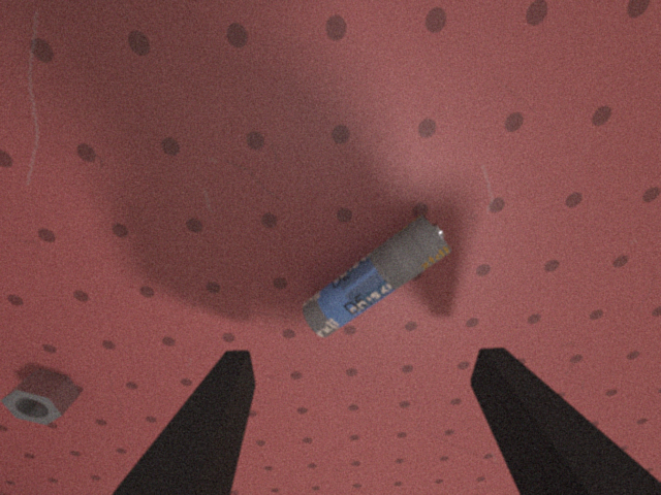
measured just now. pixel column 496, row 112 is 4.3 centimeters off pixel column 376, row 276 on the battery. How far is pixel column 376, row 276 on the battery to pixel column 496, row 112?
4.3 centimeters
